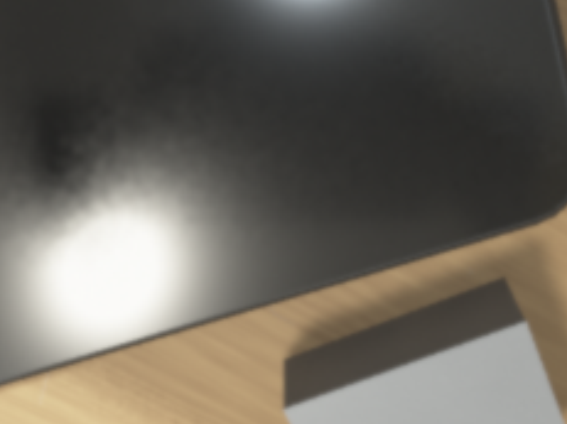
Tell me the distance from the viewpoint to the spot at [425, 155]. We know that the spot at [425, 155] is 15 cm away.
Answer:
According to the information above, 15 cm.
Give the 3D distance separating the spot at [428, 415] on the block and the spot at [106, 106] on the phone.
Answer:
Straight line: 7.3 cm.
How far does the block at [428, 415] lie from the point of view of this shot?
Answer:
It's 15.8 cm away.
